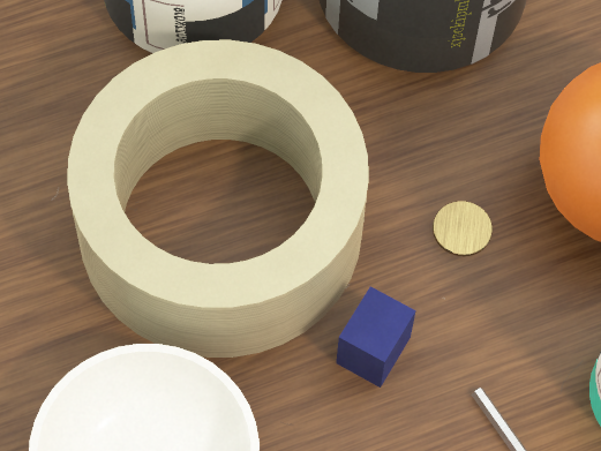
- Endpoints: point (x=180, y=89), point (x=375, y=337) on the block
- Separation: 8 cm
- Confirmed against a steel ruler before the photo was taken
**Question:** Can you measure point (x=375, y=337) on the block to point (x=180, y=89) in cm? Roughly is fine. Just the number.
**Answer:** 8

